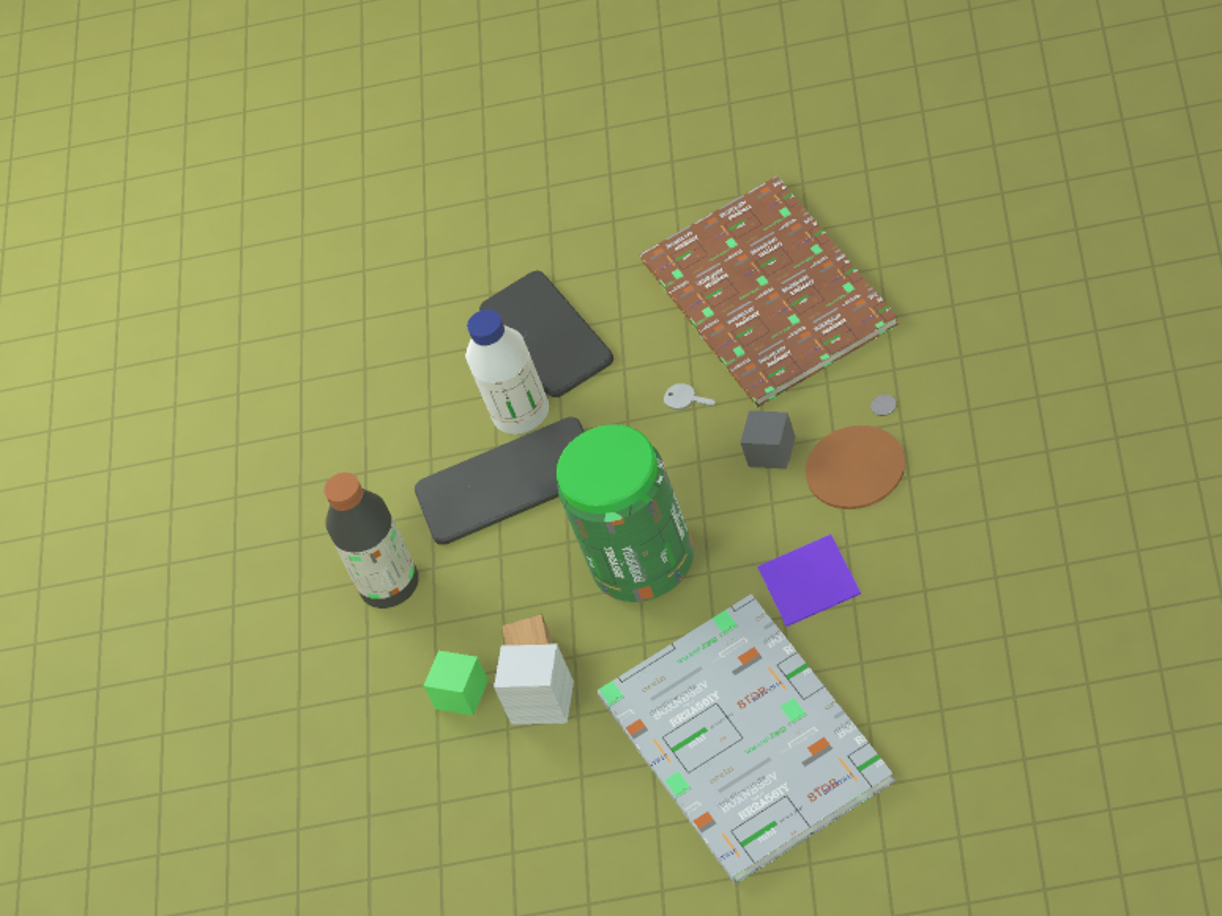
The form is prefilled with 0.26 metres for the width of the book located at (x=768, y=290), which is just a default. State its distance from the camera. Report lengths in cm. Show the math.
Physical size ≈ 14.9 cm
Opposite edges: (705, 339), (831, 240)
Size in pixels = √((831 - 705)² + (339 - 240)²) = 160 px
Focal length ≈ 3420 px
Depth = focal length × physical size / size in pixels = 3420 × 14.9 / 160 = 318.5 cm
